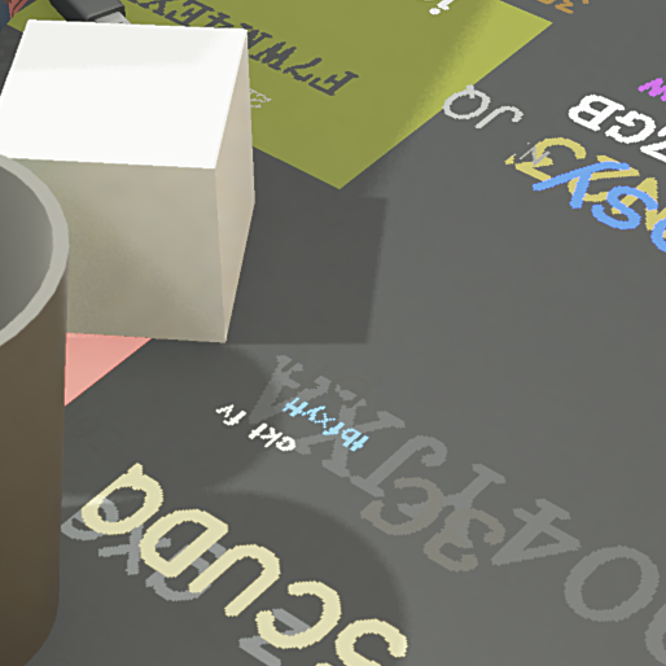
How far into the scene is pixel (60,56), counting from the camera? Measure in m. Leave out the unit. 0.563
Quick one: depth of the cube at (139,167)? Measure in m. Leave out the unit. 0.532
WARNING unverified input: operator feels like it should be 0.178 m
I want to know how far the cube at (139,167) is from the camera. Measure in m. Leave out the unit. 0.532
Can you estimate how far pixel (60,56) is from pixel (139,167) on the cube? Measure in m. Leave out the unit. 0.049
